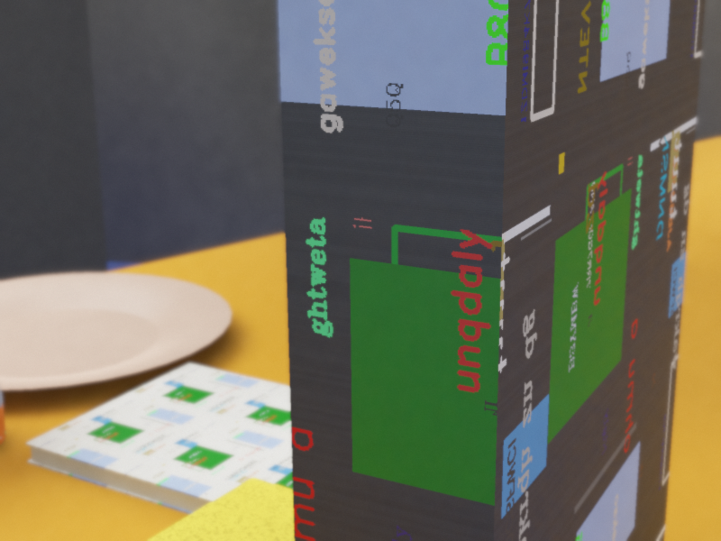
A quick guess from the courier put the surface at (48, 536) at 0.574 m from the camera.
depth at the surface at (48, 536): 0.52 m.
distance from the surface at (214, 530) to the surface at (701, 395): 0.359 m.
